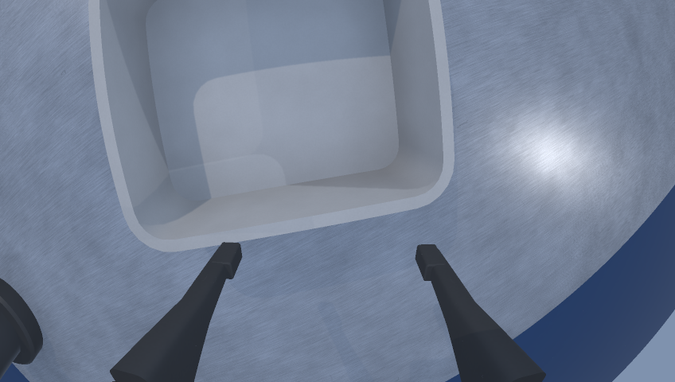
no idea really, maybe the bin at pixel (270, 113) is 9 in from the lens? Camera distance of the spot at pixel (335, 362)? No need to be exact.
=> 9 in.
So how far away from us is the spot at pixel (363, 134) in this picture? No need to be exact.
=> 7 in.
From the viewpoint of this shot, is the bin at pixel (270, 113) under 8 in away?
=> Yes.
